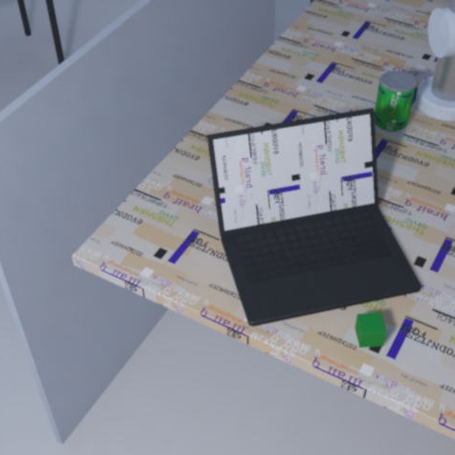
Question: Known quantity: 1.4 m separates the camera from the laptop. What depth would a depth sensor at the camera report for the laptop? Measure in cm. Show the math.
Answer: Depth = 140.0 cm (as stated)
No estimate is needed, so the answer is 140.0 cm.
